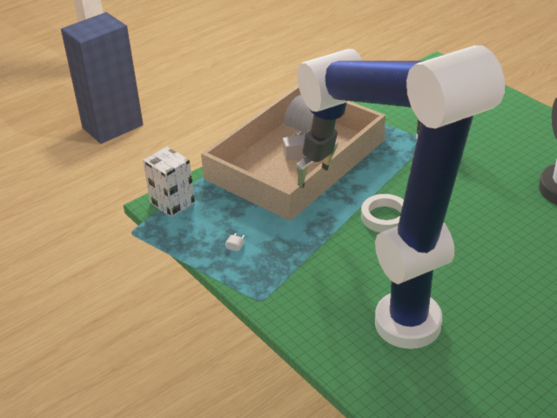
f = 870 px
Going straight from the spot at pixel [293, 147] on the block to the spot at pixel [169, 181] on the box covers 1ft.
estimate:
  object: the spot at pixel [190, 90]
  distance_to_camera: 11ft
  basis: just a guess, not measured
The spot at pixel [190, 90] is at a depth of 12ft.
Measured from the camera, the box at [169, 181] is 6ft away.
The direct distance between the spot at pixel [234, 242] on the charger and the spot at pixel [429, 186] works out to 2ft.
